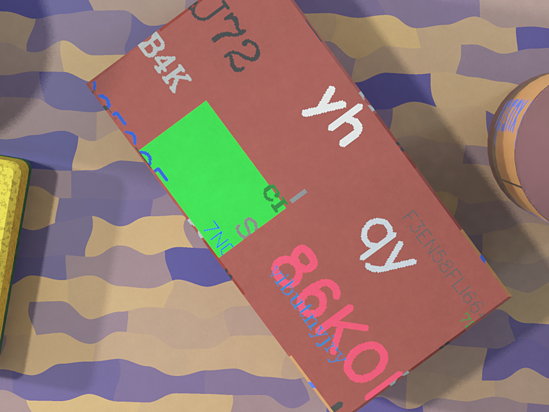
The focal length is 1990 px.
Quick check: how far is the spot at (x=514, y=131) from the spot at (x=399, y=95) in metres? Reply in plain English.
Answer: That's roughly 0.07 m.
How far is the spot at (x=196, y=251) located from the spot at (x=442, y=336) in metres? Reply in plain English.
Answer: Around 0.1 m.
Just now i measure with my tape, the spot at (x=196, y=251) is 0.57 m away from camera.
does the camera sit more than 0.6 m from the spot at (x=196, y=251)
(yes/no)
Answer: no
